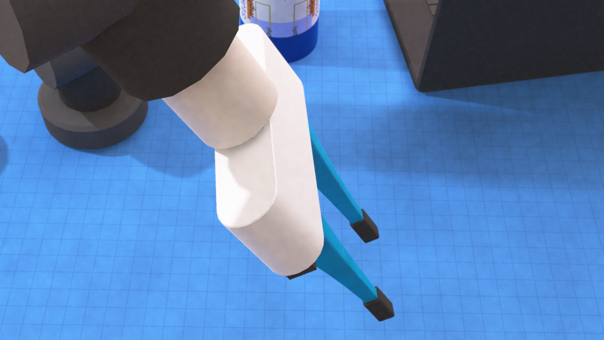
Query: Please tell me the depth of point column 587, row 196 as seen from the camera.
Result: approximately 80 centimeters
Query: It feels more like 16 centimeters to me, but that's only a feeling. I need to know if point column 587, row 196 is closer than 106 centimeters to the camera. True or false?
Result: true
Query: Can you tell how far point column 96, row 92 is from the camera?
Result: approximately 79 centimeters
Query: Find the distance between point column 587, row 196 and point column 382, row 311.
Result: approximately 40 centimeters
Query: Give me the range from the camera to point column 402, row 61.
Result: approximately 91 centimeters
